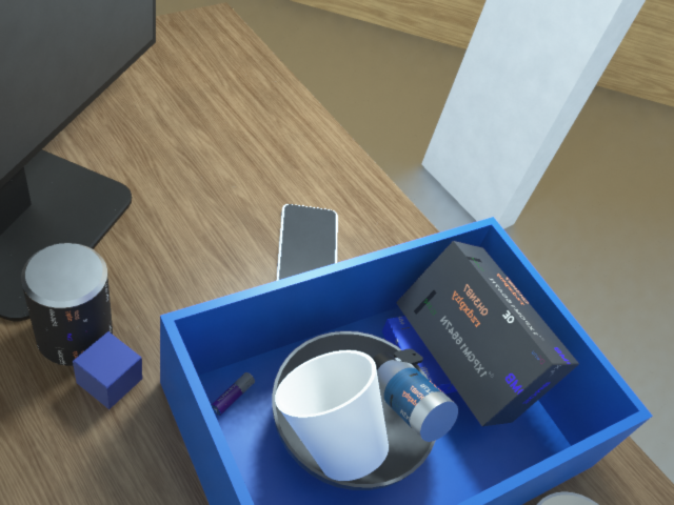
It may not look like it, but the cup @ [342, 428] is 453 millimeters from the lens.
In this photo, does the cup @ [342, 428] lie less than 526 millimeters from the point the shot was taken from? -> yes
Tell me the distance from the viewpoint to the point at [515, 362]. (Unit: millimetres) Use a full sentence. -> The distance between the lens and the point at [515, 362] is 526 millimeters.
